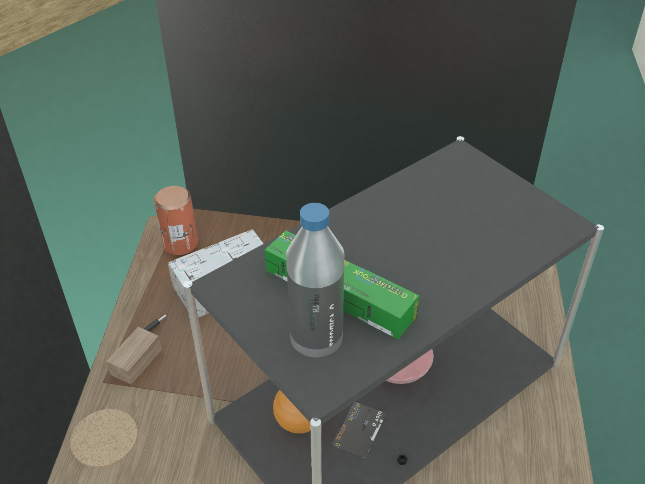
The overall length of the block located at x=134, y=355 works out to 90 millimeters.
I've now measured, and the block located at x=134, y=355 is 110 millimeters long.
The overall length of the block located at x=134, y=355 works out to 110 millimeters.
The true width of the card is 64 millimeters.
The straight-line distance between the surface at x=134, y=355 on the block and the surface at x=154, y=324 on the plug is 115 millimeters.
